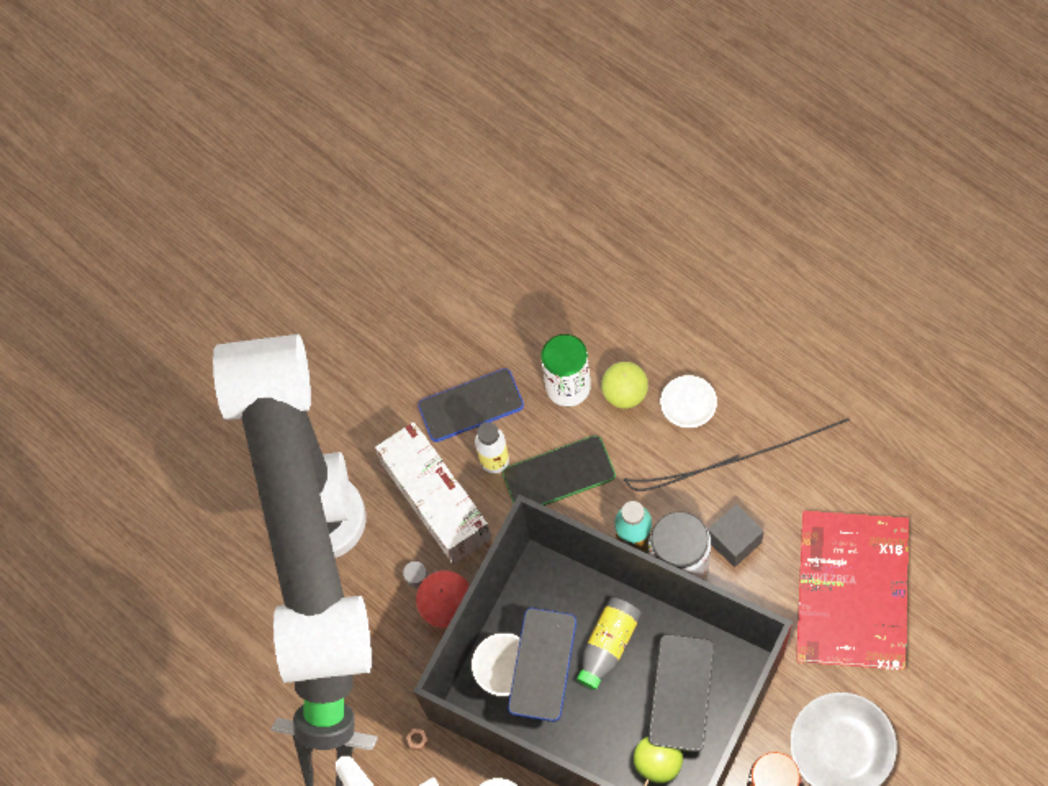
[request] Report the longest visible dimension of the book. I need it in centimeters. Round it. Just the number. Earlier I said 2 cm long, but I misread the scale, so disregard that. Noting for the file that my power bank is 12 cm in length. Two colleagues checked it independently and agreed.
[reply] 21
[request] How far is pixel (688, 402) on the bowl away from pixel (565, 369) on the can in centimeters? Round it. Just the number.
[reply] 21
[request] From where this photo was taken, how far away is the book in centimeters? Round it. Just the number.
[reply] 255
